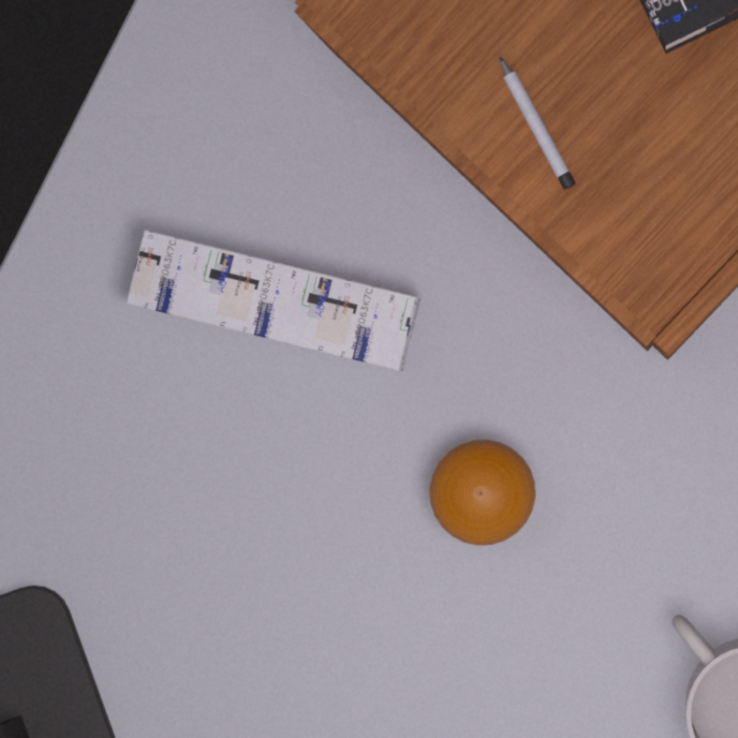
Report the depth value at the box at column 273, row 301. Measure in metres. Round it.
about 2.6 m
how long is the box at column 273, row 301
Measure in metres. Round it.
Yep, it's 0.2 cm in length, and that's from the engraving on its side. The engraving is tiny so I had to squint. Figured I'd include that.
It looks closer to 0.2 m, so I'd double-check that 0.2 cm.
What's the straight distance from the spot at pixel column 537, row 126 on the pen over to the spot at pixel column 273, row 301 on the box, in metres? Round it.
about 0.3 m
